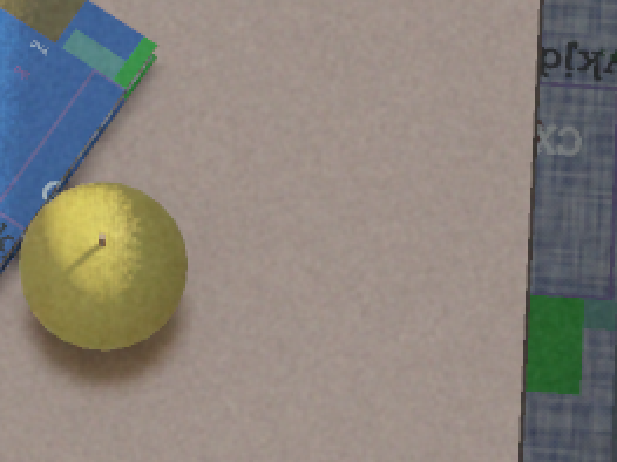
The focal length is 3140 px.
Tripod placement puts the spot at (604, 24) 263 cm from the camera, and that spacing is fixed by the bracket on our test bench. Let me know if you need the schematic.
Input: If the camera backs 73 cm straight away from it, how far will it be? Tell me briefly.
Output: Going by the figure you gave, it's 336 cm.
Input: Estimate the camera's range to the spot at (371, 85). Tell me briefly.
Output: The camera is 172 cm from the spot at (371, 85).
